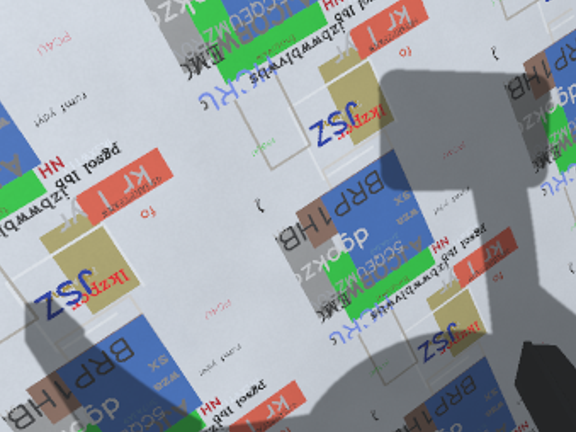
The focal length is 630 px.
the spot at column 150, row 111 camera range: 0.144 m
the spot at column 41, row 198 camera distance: 0.141 m
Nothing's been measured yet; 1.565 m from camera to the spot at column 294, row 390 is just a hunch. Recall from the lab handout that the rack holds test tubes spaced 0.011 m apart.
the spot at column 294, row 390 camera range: 0.186 m
